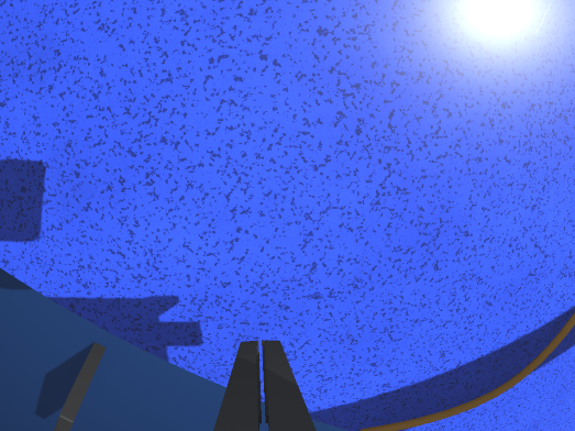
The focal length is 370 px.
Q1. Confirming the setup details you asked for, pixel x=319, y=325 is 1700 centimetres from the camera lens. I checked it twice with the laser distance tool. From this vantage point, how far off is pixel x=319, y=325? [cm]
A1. Roughly 18.9 centimetres. The 1700 centimetres figure must have the wrong number or unit.

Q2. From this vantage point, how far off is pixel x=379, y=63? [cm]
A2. about 14.2 centimetres

